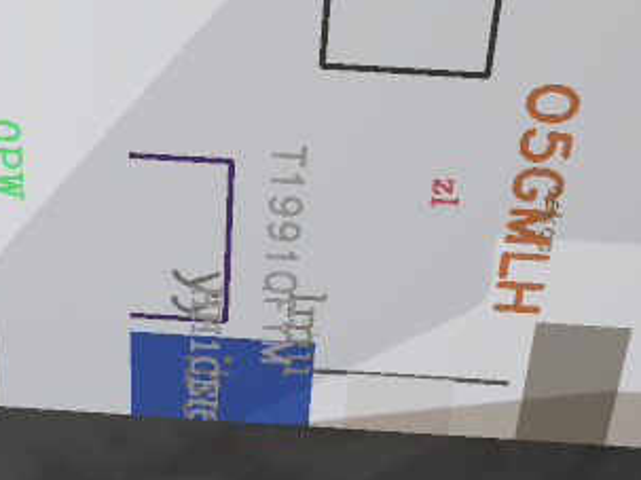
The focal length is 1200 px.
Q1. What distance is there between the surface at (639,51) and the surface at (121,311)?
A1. 5 cm

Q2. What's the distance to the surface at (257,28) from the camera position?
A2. 10 cm

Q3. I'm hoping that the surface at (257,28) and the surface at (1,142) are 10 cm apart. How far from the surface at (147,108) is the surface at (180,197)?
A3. 1 cm

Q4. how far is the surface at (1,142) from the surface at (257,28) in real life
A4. 3 cm

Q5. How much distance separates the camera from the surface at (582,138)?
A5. 11 cm

